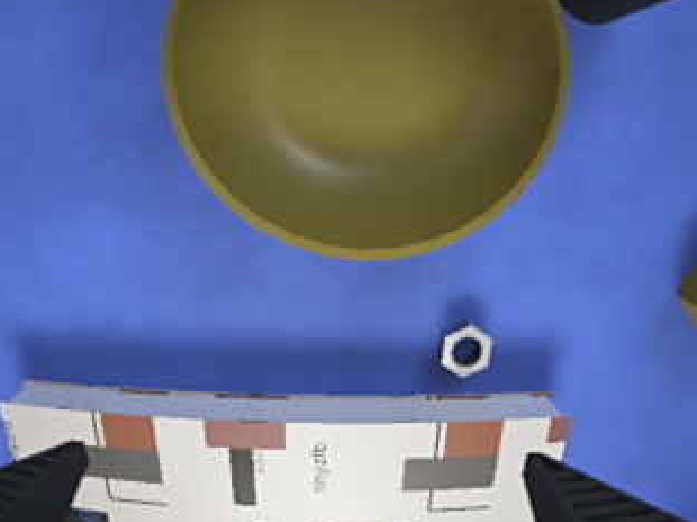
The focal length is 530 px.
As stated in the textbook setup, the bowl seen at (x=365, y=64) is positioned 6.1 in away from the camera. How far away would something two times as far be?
12.2 in
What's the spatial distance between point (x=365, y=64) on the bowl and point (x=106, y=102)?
3.3 in
